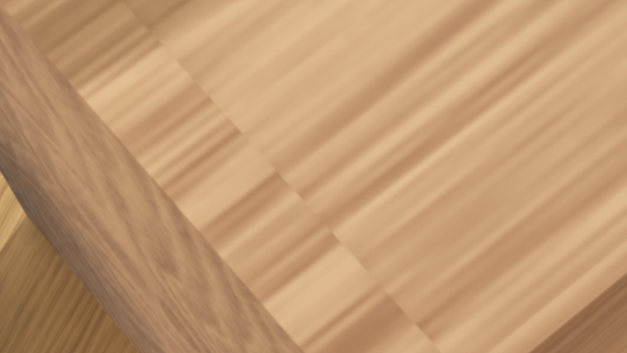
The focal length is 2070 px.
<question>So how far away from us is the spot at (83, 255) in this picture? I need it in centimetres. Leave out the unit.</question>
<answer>54.2</answer>
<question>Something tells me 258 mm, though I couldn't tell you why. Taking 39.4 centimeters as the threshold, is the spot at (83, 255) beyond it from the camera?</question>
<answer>yes</answer>
